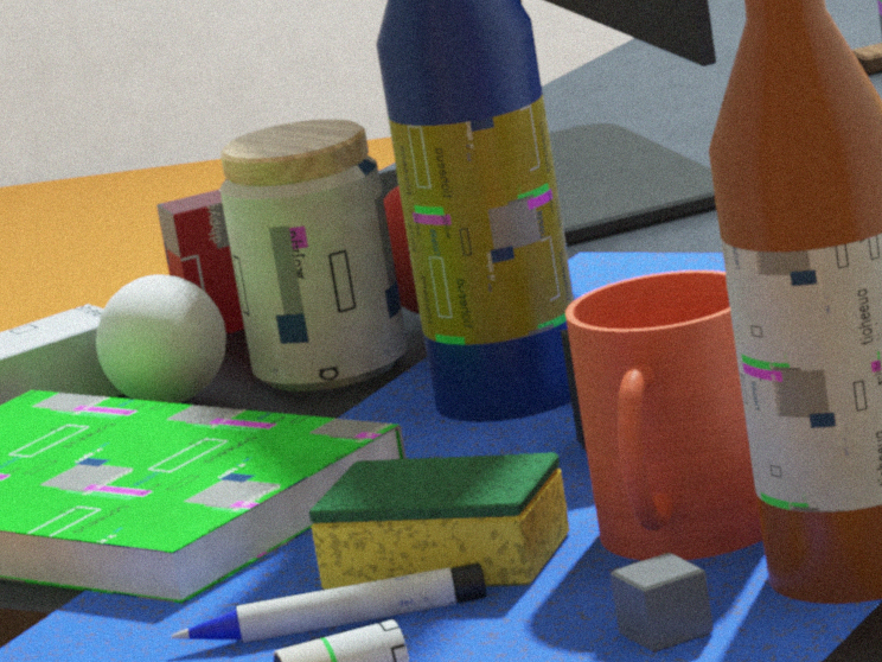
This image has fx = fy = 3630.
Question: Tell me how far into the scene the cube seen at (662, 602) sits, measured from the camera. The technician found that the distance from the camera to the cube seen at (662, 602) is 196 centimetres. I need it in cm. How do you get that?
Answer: Depth: about 196.0 cm (your figure)
No estimate is needed, so the answer is 196.0 cm.
